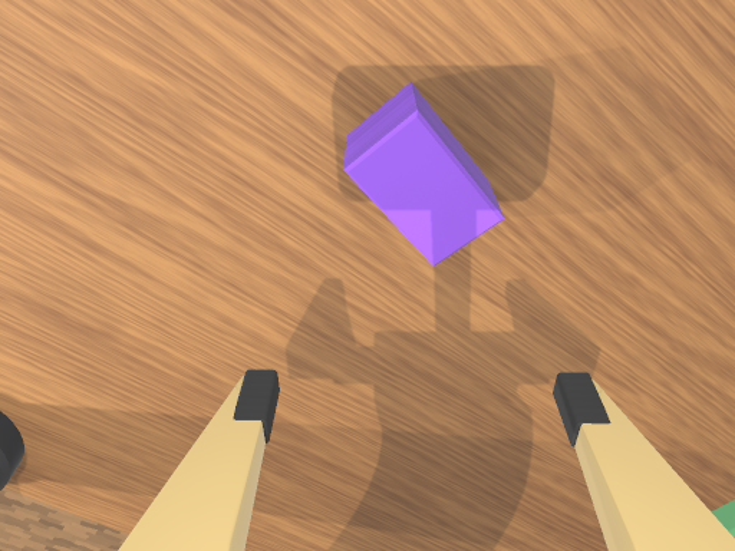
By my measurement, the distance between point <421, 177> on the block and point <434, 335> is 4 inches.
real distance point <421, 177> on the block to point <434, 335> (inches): 4
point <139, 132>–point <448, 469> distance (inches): 9
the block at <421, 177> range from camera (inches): 7
